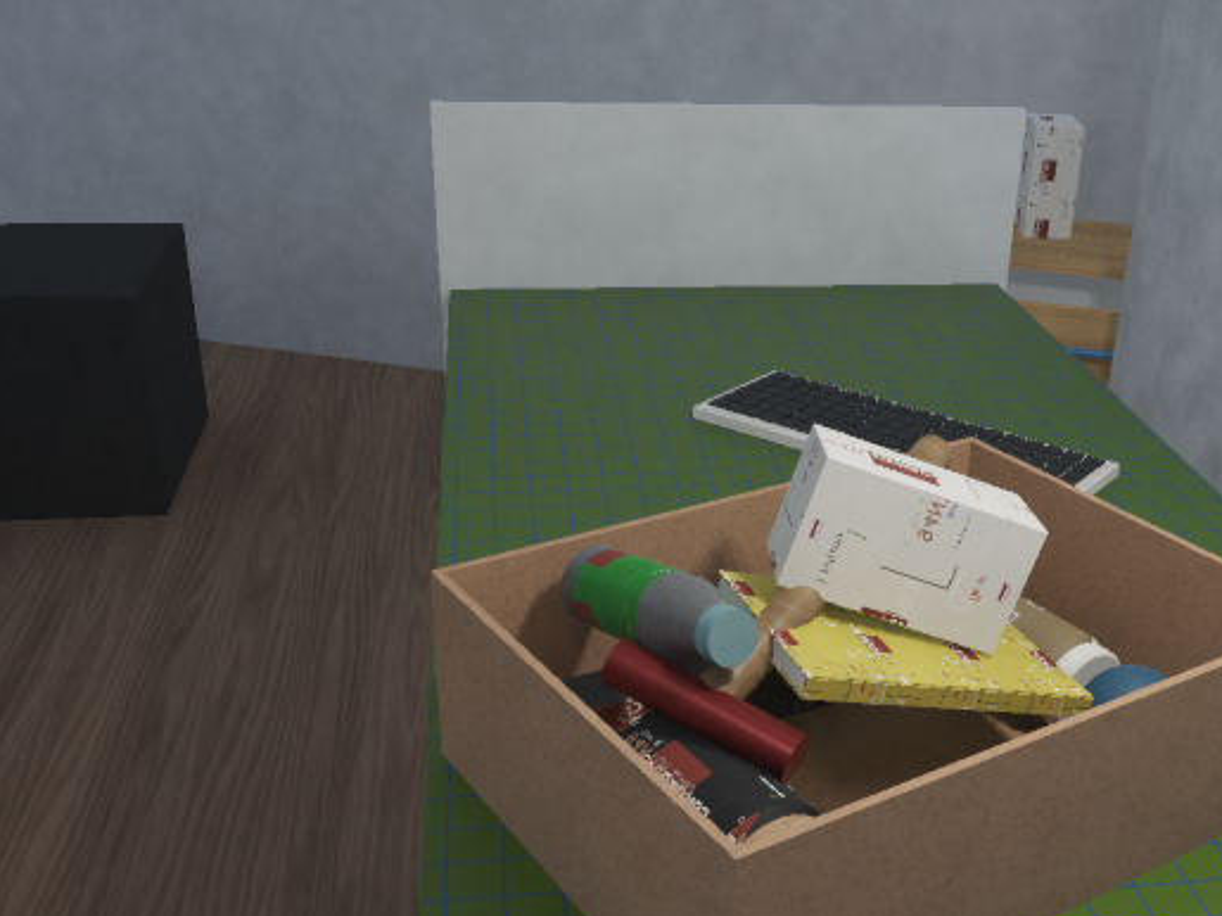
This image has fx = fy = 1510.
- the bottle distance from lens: 77.4cm.
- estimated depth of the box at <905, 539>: 82cm.
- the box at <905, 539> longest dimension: 14.1cm.
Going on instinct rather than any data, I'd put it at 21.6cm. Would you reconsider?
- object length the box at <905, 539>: 14.1cm.
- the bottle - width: 4.2cm.
